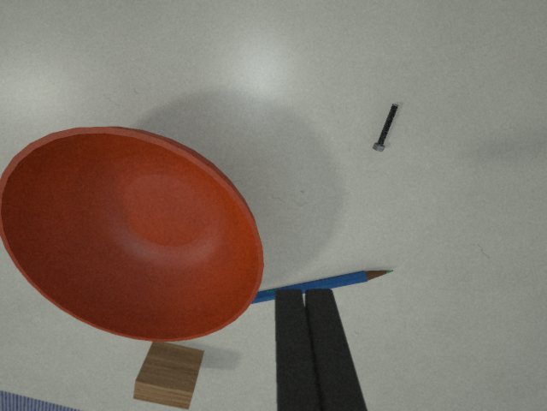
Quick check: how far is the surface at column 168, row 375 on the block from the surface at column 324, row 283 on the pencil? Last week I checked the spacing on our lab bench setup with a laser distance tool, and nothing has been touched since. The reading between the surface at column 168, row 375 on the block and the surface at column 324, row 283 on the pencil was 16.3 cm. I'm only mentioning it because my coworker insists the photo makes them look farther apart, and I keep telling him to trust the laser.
16.3 cm
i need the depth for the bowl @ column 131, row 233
22.3 cm
